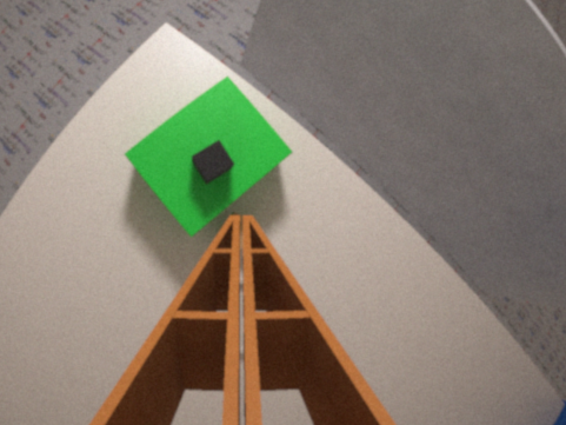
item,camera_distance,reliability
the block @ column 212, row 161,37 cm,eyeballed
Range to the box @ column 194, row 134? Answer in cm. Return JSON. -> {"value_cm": 36.4}
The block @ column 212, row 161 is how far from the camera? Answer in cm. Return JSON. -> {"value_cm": 33.7}
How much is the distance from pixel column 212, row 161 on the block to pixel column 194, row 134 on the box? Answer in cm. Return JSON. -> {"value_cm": 5.3}
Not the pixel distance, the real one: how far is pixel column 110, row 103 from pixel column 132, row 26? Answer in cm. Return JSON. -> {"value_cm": 87.7}
